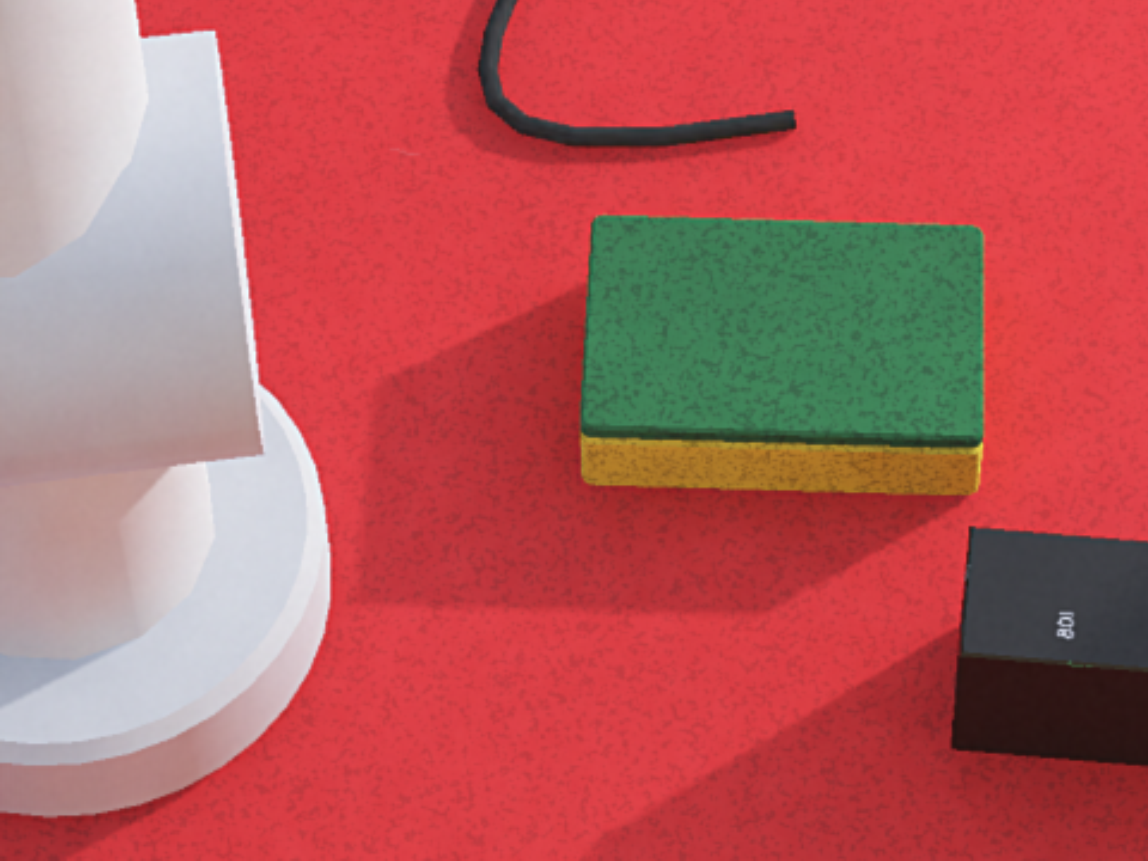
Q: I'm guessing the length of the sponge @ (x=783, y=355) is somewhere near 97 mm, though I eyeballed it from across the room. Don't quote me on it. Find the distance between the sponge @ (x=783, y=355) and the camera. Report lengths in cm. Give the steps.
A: Actual size ≈ 10.5 cm
Opposite edges: (584, 349), (981, 360)
Apparent size = √((981 − 584)² + (360 − 349)²) = 397 px
Focal length ≈ 4520 px
Depth = focal length × actual size / apparent size = 4520 × 10.5 / 397 = 119.5 cm
